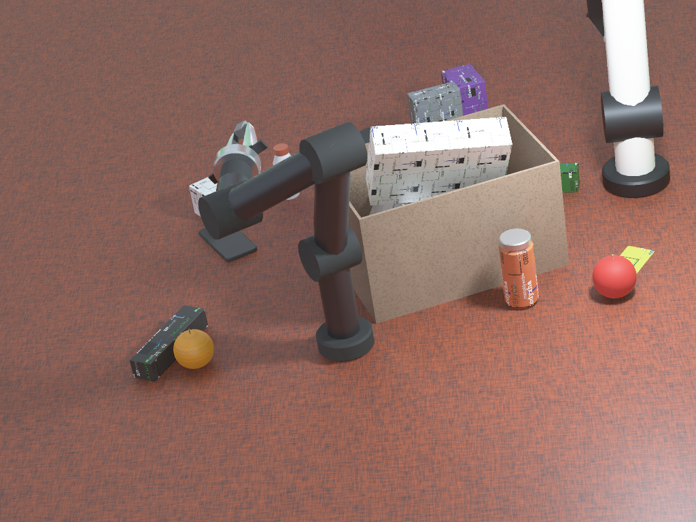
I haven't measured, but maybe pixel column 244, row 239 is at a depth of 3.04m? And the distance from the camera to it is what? 3.59m
